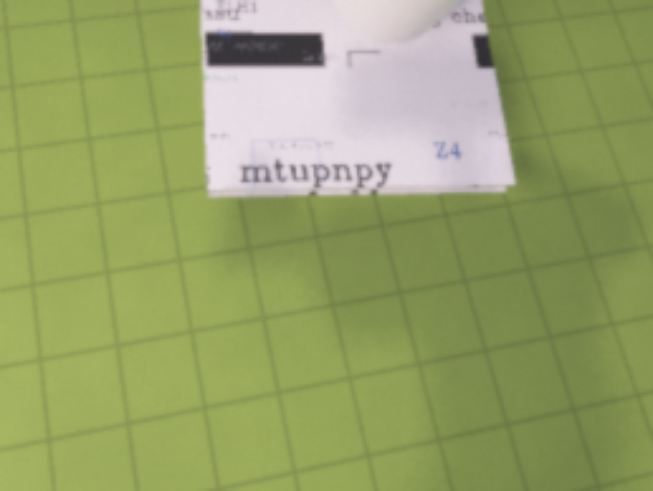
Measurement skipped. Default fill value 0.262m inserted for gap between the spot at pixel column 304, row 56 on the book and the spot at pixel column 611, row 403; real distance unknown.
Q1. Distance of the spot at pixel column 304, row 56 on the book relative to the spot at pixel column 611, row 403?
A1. Straight line: 0.231m.

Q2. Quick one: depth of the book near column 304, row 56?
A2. Somewhere near 0.378m.

